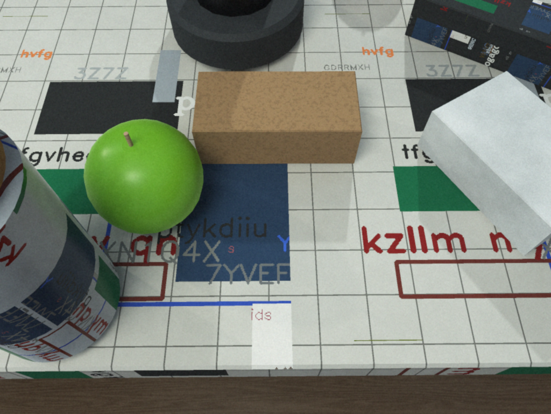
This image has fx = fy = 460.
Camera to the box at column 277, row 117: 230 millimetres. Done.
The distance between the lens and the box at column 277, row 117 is 230 millimetres.
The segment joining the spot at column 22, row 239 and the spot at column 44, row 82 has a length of 184 millimetres.
